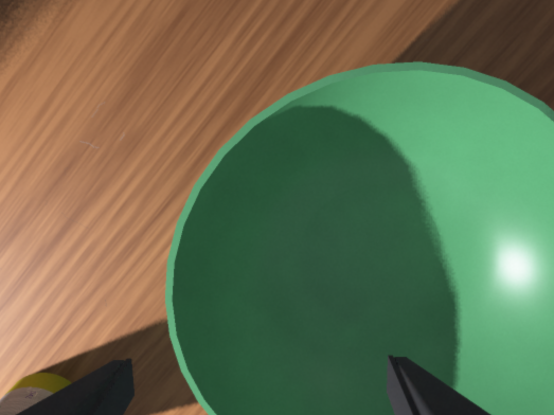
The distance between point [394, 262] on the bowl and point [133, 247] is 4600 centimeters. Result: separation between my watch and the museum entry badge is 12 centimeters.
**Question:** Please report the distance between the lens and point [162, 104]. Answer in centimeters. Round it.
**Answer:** ~25 centimeters

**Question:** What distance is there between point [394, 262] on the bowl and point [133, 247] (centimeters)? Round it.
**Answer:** It looks closer to 15 centimeters, so I'd double-check that 4600 centimeters.

